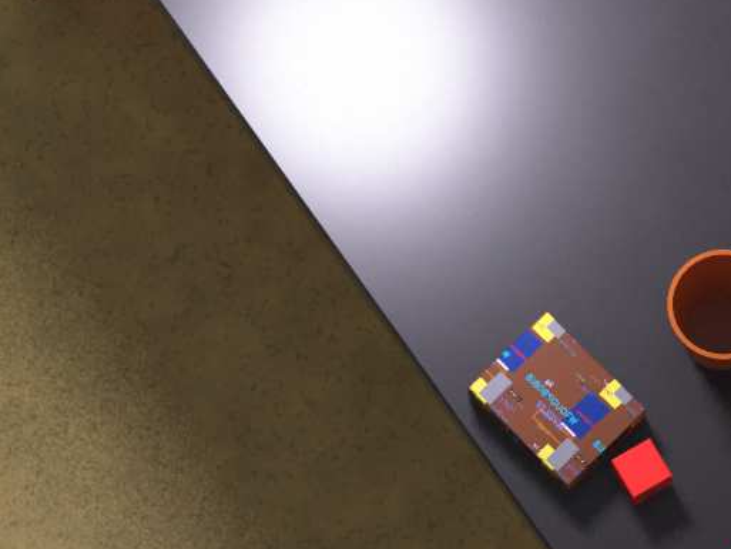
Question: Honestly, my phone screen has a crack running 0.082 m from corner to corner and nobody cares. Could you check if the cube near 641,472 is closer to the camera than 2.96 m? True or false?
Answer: False.

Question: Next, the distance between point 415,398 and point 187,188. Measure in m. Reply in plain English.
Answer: That's roughly 0.23 m.

